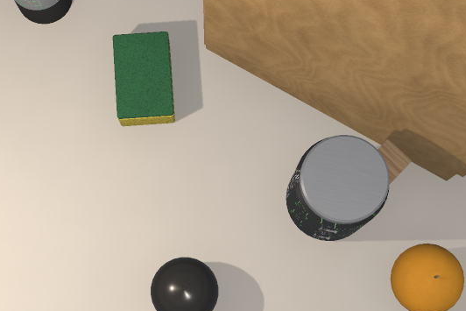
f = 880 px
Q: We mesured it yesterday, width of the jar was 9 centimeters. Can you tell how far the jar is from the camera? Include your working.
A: Actual span = 9.0 cm (your figure)
Edges: (304, 155), (370, 220)
Span in pixels = sqrt((370 - 304)**2 + (220 - 155)**2) = 93 px
Depth = focal length * actual span / span in pixels = 880 * 9.0 / 93 = 85.2 cm
